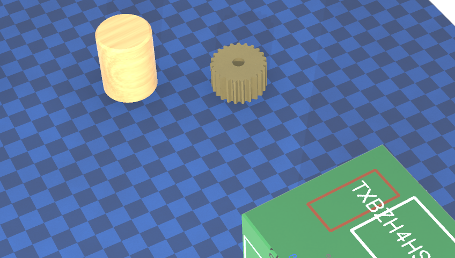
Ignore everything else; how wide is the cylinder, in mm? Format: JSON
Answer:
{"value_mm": 35}
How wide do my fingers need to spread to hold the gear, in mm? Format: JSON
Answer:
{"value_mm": 35}
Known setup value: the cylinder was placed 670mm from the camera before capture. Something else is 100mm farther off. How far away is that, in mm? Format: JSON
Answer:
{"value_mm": 770}
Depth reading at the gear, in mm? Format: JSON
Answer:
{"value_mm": 687}
